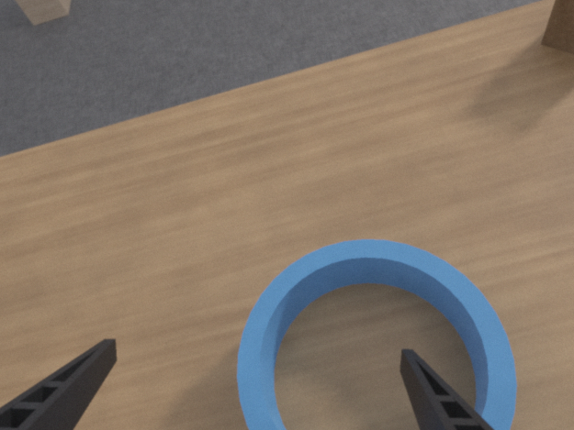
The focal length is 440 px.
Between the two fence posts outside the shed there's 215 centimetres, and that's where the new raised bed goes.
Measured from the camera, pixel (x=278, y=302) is 17 centimetres away.
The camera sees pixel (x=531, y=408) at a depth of 15 centimetres.
